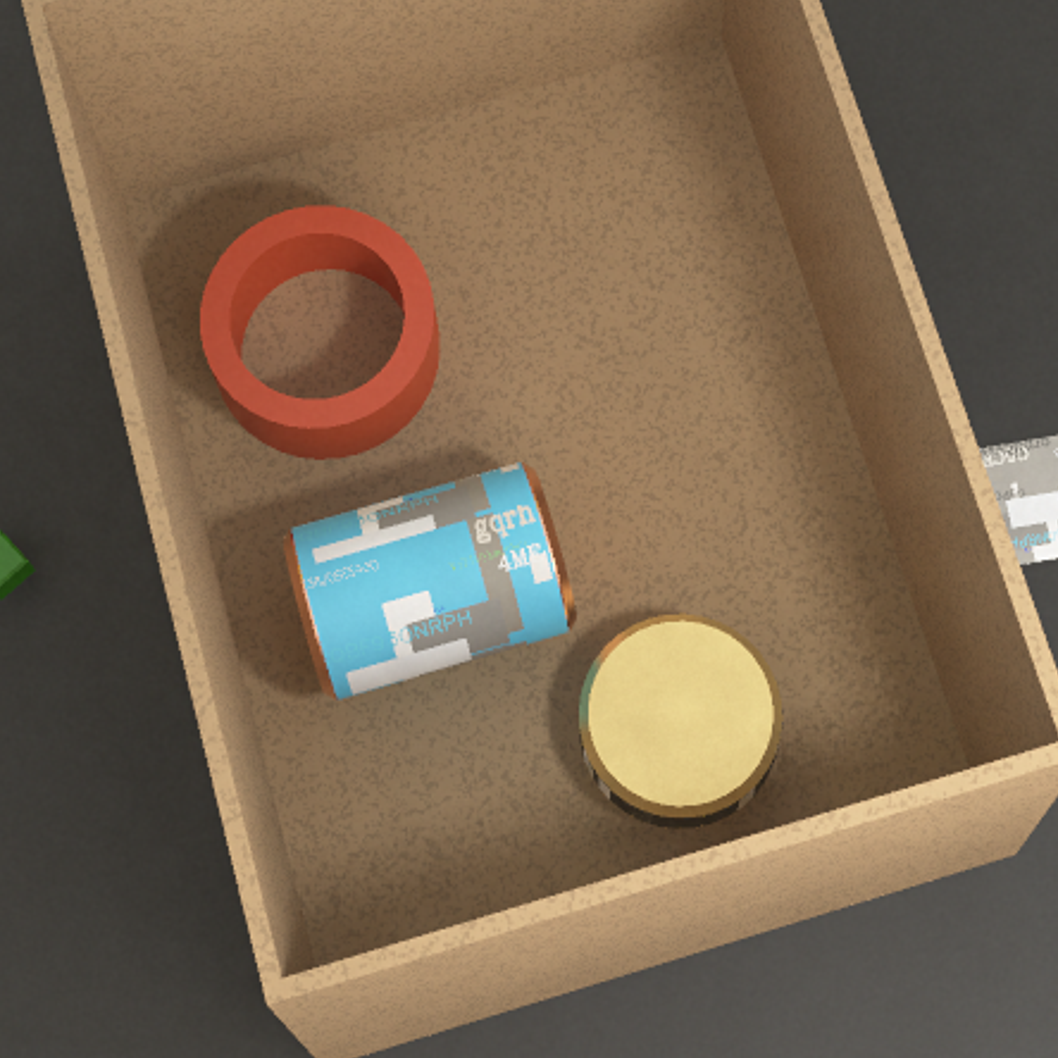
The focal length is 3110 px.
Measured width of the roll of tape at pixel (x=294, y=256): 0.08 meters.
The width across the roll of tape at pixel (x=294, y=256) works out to 0.08 meters.
